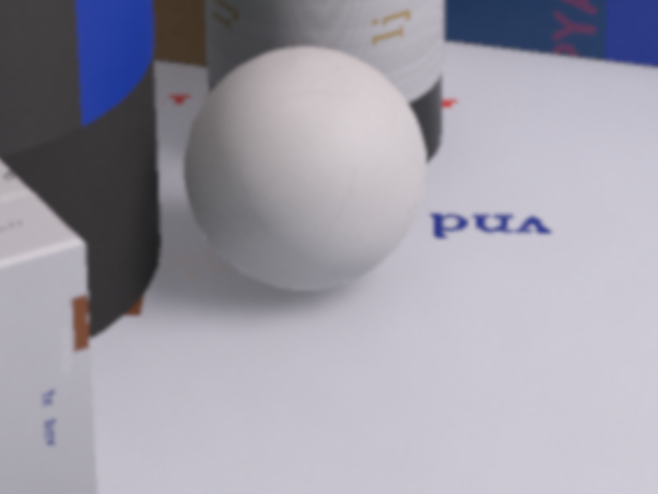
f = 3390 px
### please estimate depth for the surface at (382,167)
555 mm

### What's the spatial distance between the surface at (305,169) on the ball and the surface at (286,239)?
12 mm

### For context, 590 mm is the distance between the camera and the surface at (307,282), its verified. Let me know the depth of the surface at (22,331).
522 mm

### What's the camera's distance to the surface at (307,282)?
590 mm

